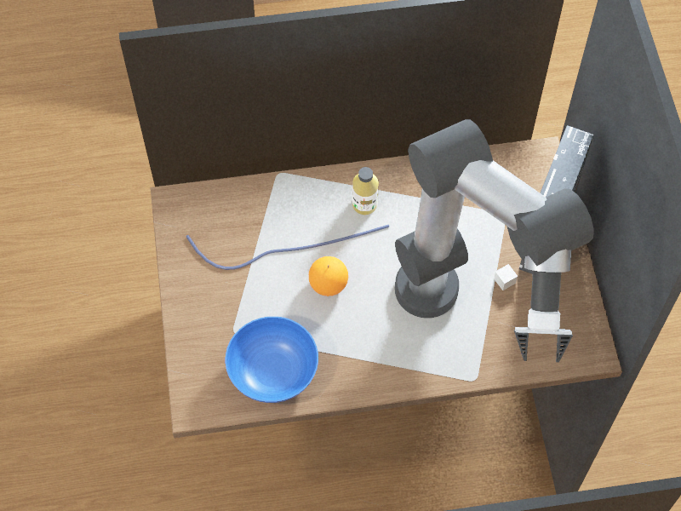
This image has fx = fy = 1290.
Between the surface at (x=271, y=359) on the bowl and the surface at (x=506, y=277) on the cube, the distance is 0.51 m.
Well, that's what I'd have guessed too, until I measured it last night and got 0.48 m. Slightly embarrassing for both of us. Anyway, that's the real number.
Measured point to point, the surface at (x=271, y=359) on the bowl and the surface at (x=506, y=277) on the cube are 0.48 m apart.
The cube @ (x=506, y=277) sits 2.5 m from the camera.
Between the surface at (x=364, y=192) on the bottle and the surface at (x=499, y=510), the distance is 0.7 m.
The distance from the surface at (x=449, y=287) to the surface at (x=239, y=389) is 0.45 m.
